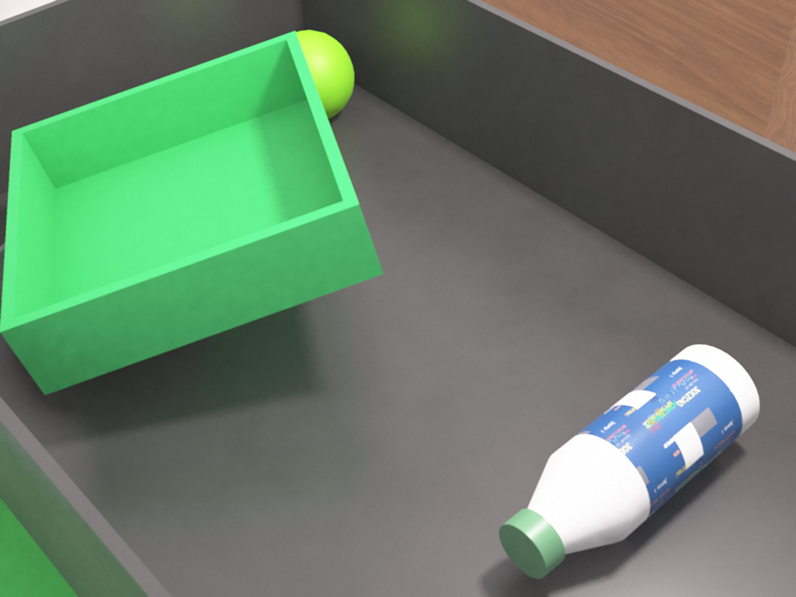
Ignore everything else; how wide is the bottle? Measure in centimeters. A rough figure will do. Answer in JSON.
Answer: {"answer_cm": 5}
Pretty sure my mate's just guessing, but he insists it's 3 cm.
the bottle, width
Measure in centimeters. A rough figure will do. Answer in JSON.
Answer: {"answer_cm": 5}
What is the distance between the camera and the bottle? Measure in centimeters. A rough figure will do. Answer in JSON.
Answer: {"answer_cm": 51}
